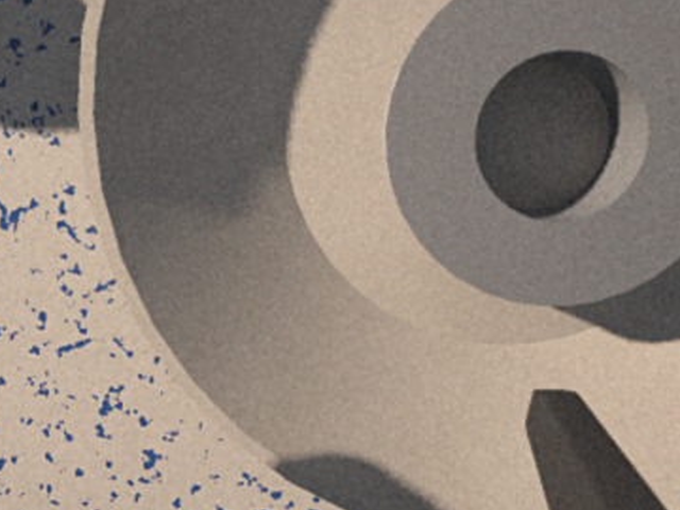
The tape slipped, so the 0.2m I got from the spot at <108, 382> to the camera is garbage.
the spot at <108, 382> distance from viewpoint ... 0.16m.
